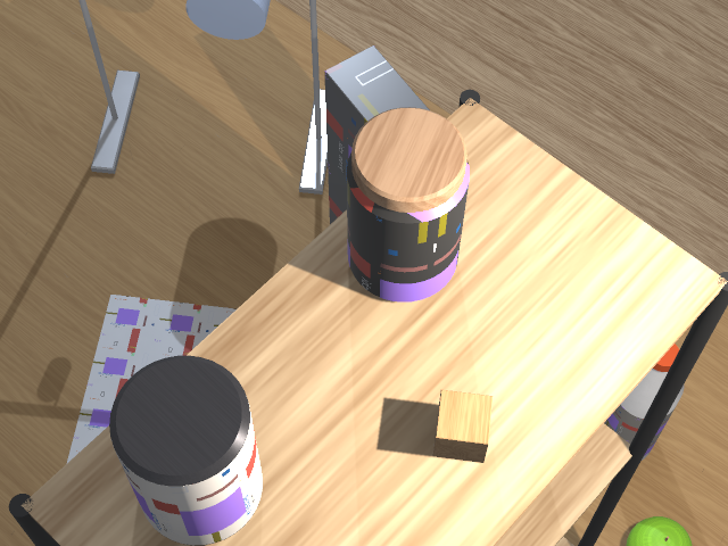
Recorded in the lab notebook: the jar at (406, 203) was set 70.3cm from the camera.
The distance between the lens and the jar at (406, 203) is 70.3cm.
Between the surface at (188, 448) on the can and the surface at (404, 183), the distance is 19.4cm.
